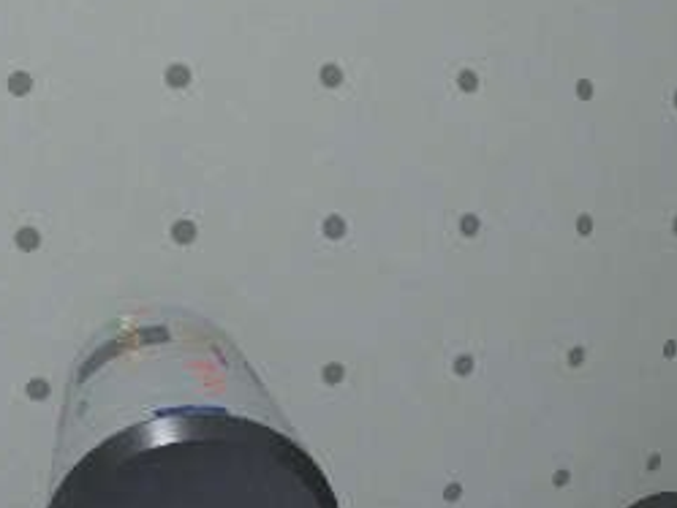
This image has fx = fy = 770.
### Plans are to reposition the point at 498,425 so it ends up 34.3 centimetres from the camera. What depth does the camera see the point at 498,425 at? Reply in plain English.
The point at 498,425 sits 30.6 centimetres from the camera.

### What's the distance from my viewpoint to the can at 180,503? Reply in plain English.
The range from the camera to the can at 180,503 is 14.5 centimetres.

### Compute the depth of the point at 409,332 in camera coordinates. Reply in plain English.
The depth of the point at 409,332 is 28.9 centimetres.

